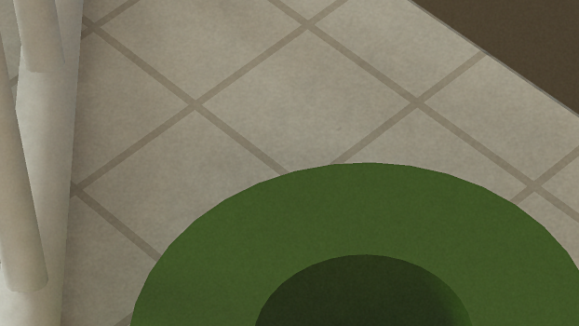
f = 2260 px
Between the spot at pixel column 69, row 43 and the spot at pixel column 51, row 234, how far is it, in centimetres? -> Around 4.2 cm.
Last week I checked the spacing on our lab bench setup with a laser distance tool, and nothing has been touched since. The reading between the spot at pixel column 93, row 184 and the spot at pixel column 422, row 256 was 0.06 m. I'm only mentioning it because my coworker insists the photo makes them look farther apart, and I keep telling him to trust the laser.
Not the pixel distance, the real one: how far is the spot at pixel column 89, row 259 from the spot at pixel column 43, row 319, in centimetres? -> Around 2.2 cm.
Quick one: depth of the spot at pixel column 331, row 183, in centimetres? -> Around 32 cm.
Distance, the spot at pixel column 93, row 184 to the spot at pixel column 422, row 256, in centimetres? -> 6 cm.
